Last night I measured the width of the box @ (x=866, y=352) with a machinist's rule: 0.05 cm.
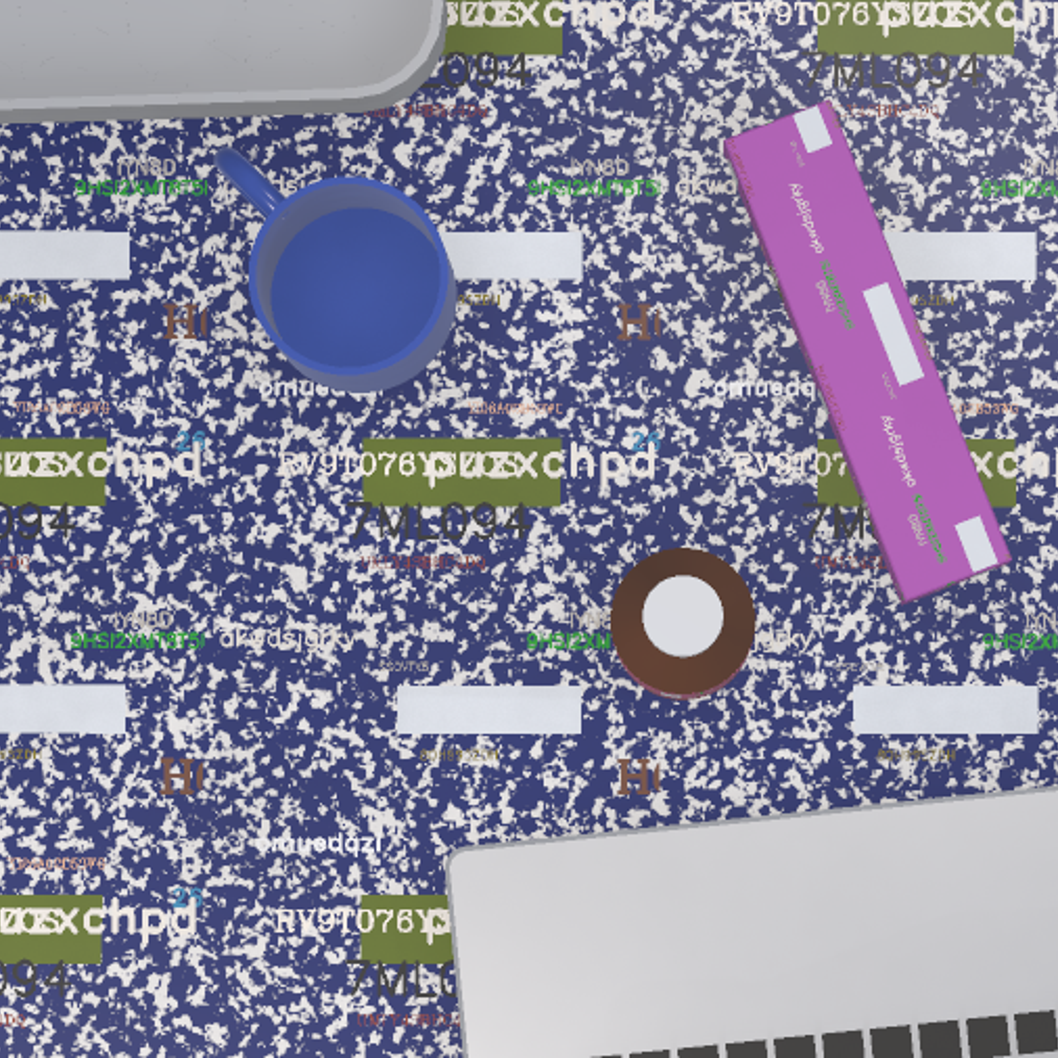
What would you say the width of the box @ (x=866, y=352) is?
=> That 0.05 cm doesn't fit this picture. I'd estimate 0.05 m.
